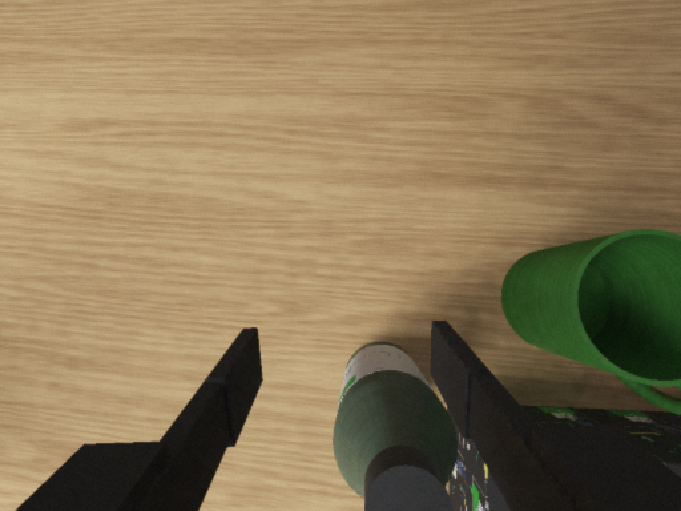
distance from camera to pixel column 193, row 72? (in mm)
294 millimetres
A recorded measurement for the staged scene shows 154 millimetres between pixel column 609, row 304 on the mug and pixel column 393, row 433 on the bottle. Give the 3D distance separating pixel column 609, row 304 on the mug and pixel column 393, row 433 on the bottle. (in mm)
154 millimetres
